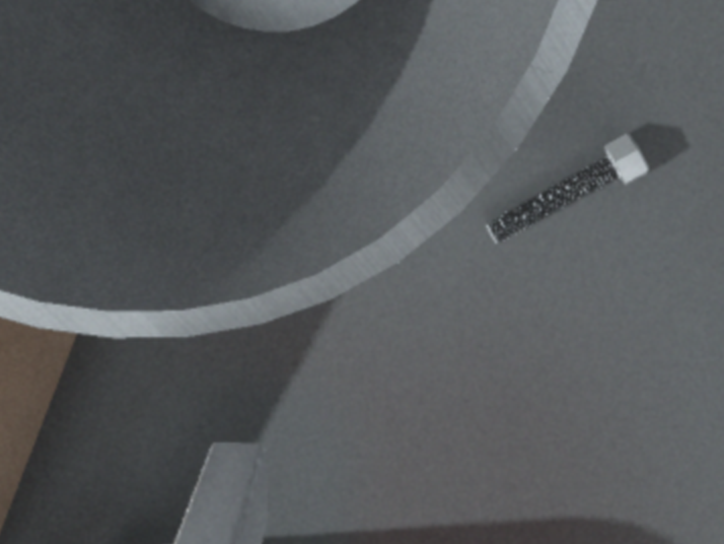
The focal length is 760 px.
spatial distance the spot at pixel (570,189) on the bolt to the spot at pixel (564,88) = 2.2 centimeters.
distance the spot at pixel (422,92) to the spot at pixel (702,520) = 18.2 centimeters.
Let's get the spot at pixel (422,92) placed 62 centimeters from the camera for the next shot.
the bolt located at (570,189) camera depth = 17 centimeters.
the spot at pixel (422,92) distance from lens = 8.9 centimeters.
